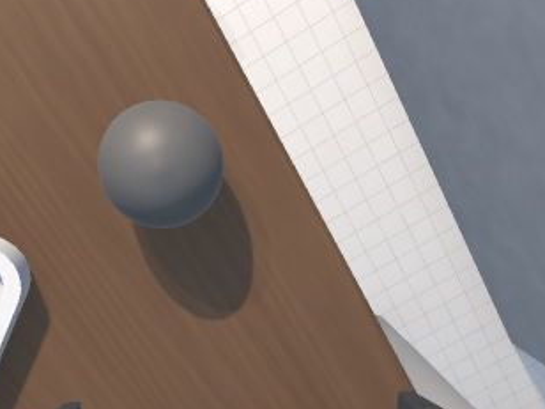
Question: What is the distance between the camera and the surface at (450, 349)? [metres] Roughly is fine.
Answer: The camera is 1.13 m from the surface at (450, 349).

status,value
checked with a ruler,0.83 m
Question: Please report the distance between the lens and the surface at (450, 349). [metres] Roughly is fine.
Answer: 0.83 m, going by the figure you gave.

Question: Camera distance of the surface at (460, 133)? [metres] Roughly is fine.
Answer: The camera is 0.65 m from the surface at (460, 133).

